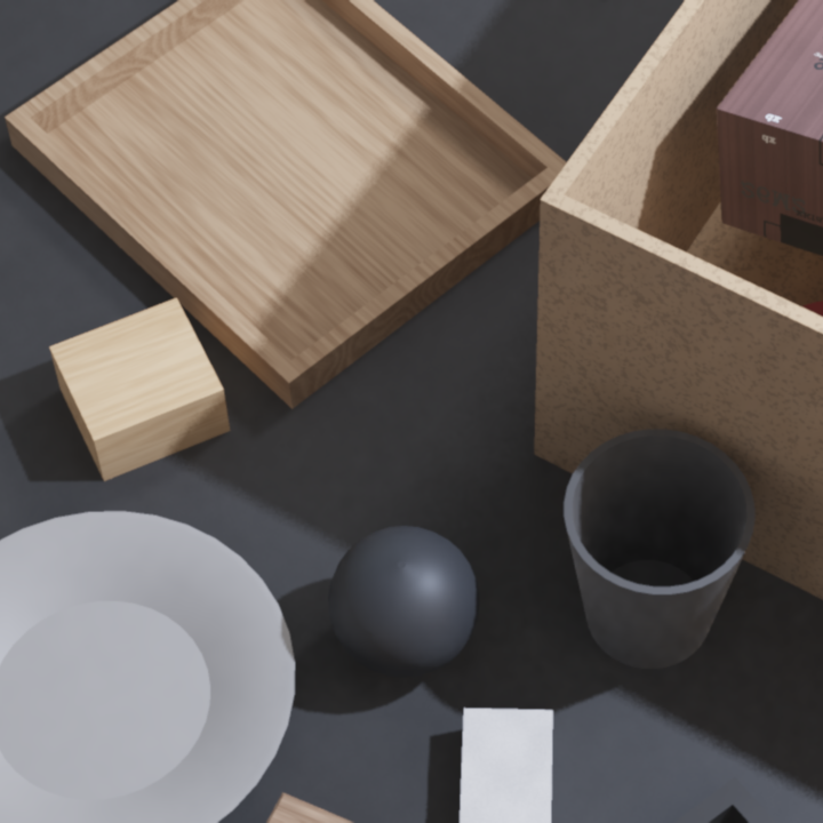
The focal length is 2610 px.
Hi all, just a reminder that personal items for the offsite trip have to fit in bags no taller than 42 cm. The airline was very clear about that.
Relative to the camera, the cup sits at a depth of 100.9 cm.
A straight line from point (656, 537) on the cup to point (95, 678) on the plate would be 22.1 cm long.
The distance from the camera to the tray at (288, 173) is 112 cm.
